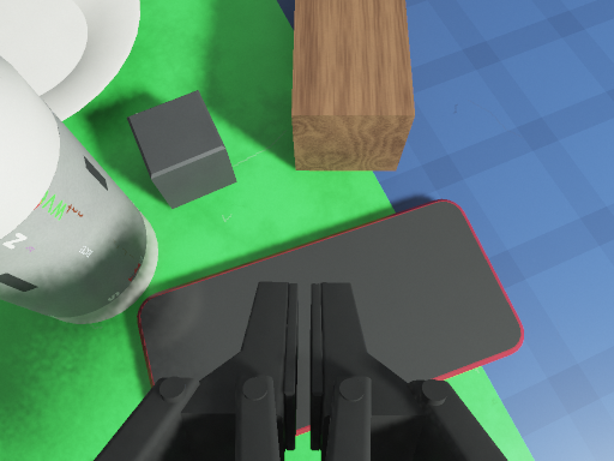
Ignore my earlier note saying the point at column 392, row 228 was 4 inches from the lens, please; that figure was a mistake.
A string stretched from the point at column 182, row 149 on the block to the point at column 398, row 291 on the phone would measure 4.1 inches.
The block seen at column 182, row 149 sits 7.3 inches from the camera.
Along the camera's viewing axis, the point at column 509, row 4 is 10 inches out.
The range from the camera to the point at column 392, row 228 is 7.7 inches.
